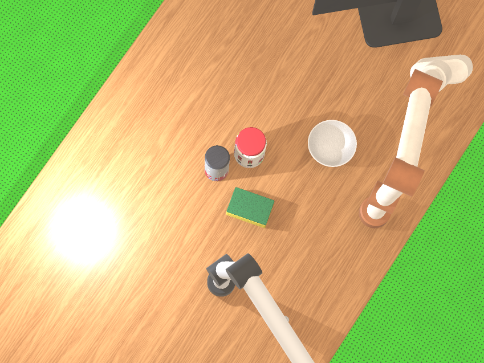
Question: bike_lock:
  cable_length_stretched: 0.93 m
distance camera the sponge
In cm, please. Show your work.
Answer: Real size ~ 7.9 cm
Endpoints: (245, 221), (254, 194)
Size in pixels = sqrt((254 - 245)**2 + (221 - 194)**2) = 28 px
Focal length ~ 1100 px
Depth = focal length * real size / size in pixels = 1100 * 7.9 / 28 = 310.4 cm
